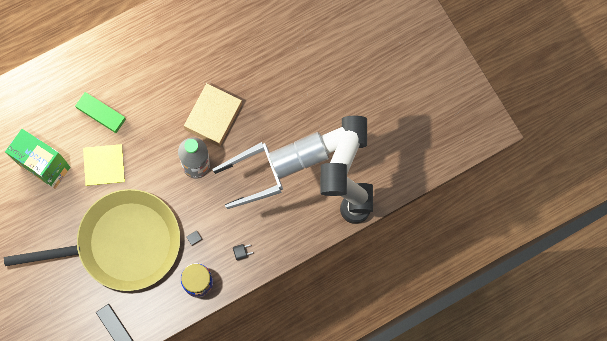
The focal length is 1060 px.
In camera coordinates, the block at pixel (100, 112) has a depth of 254 cm.
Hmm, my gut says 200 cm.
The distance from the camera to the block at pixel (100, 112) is 254 cm.
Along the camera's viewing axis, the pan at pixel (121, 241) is 250 cm out.
